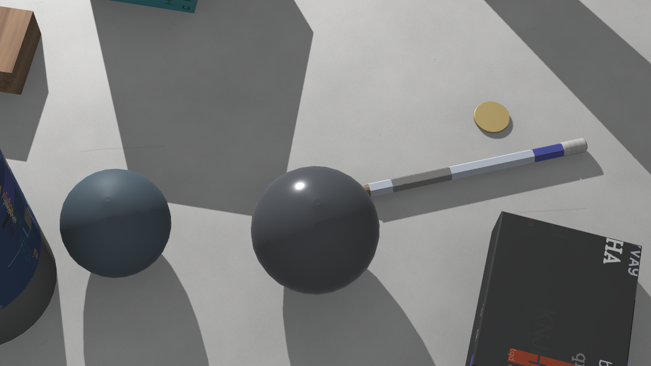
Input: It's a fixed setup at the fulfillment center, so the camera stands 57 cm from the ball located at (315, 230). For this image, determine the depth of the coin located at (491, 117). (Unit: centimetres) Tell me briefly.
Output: That's 69 cm.
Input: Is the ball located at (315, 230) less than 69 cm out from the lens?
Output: Yes
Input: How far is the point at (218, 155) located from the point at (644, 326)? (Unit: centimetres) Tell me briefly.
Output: 30 cm
